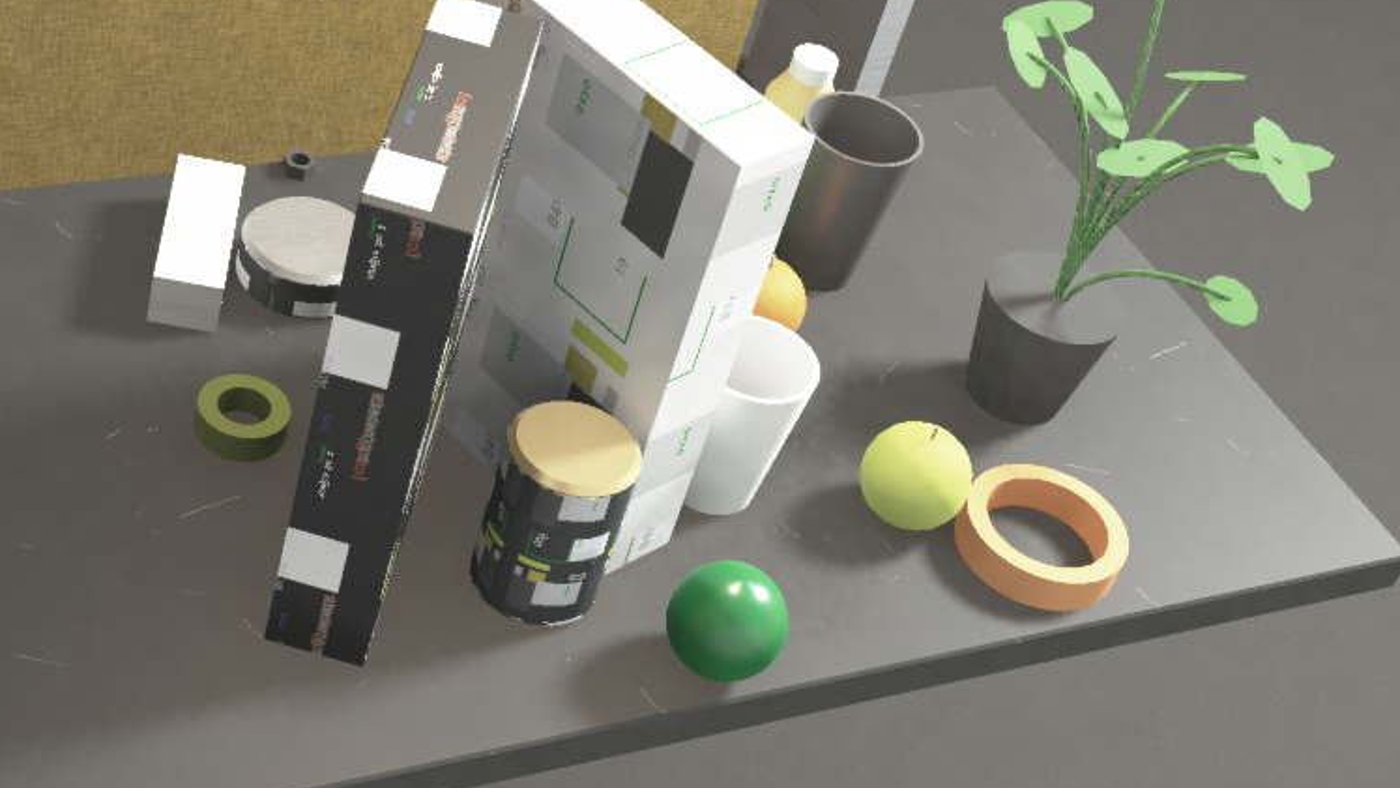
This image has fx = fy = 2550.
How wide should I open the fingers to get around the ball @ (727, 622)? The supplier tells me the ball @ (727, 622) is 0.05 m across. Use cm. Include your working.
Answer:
Actual span = 5.0 cm (given)
So the width is 5.0 cm.
